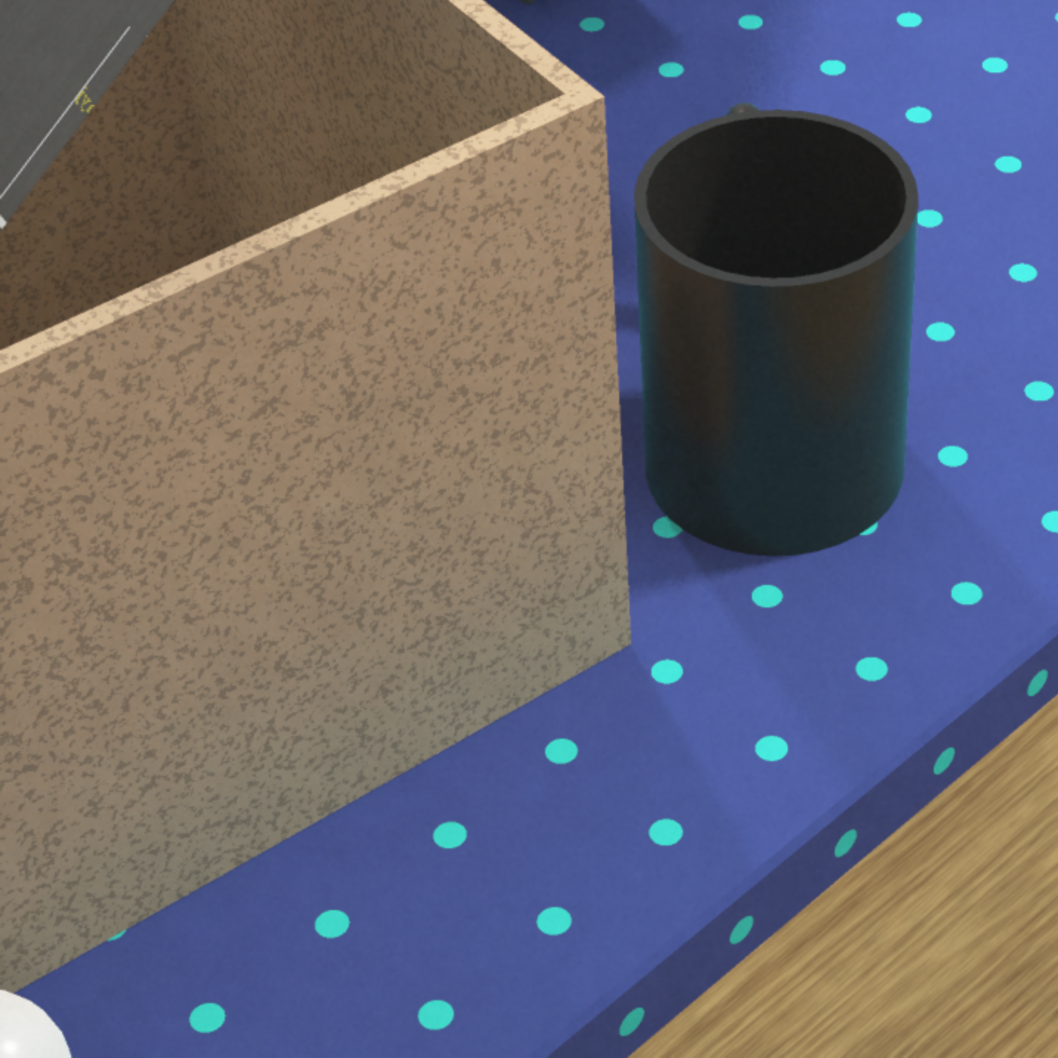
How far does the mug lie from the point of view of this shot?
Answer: 26.4 inches
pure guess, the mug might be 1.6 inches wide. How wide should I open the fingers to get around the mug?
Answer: 2.7 inches
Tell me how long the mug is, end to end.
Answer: 4.5 inches
